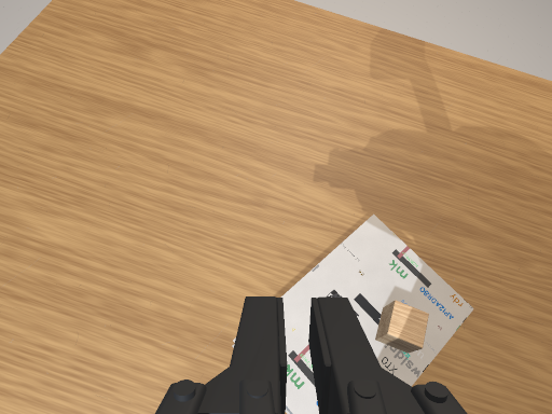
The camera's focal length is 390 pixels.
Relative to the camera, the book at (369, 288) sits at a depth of 40.3cm.
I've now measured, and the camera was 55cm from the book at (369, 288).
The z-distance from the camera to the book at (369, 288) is 55cm.
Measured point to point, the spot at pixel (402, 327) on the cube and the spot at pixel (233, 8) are 73.3cm apart.
